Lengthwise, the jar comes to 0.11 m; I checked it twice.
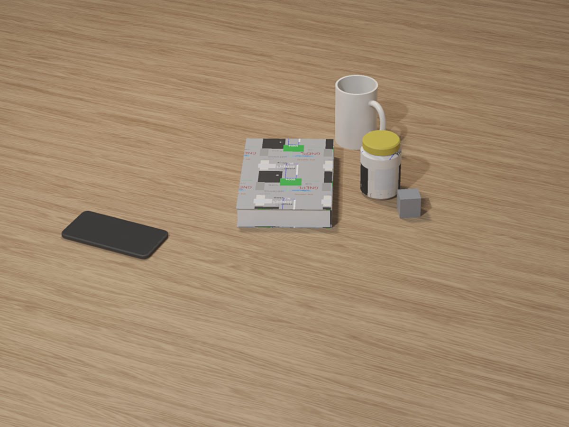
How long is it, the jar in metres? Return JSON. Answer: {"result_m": 0.11}
